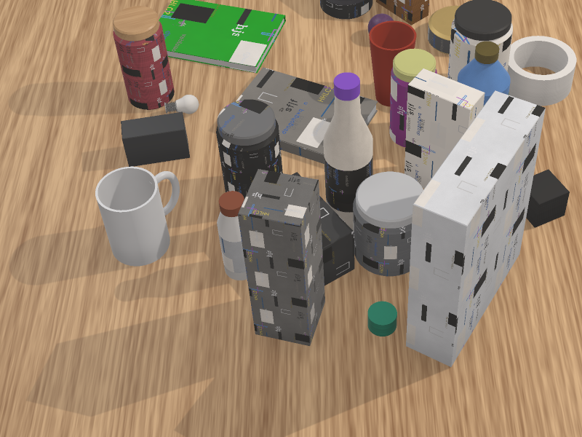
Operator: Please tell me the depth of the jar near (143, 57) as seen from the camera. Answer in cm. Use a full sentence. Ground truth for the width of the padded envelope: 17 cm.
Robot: Along the camera's viewing axis, the jar near (143, 57) is 139 cm out.
